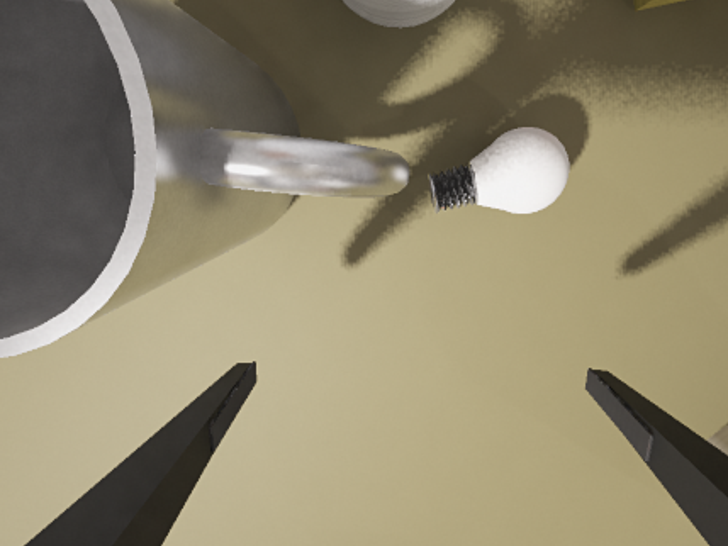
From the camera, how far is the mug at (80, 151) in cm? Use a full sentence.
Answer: The scene depth at the mug at (80, 151) is 13.8cm.
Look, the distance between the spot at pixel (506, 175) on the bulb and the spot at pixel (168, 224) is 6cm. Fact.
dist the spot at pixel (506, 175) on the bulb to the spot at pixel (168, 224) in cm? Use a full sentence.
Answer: The 3D distance between the spot at pixel (506, 175) on the bulb and the spot at pixel (168, 224) comes to 6cm.
